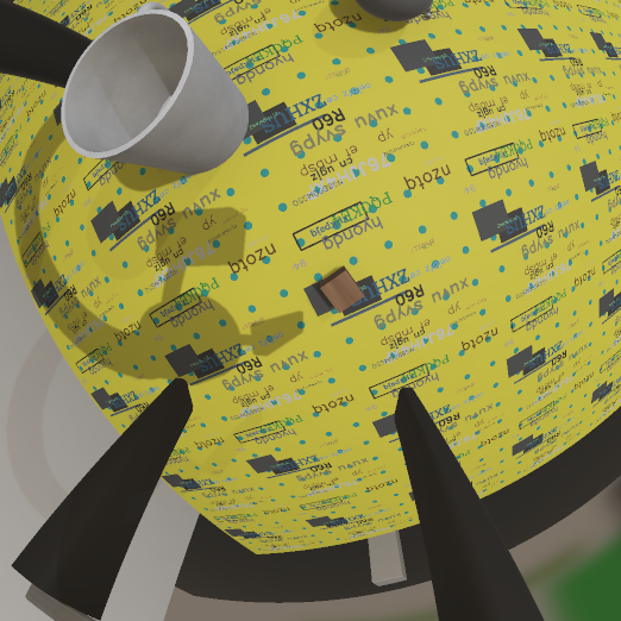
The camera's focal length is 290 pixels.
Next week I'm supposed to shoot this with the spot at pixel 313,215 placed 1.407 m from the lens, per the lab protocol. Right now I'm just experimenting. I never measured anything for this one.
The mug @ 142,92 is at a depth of 0.142 m.
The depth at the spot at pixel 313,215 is 0.208 m.
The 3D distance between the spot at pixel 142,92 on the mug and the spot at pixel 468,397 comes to 0.396 m.
